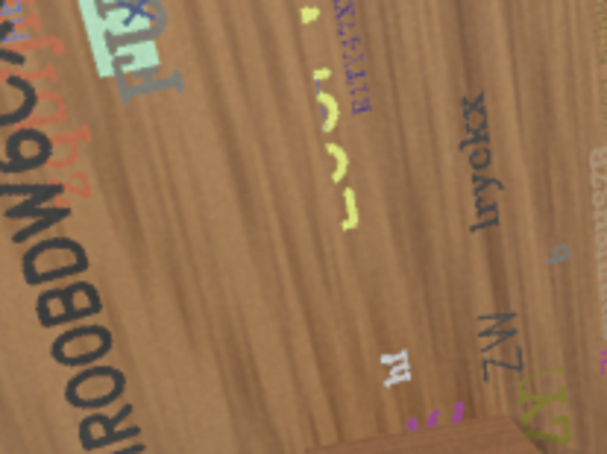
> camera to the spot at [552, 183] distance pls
20.2cm
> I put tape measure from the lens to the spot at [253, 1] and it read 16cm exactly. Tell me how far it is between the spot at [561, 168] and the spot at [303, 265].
5.5cm
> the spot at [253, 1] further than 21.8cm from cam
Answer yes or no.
no
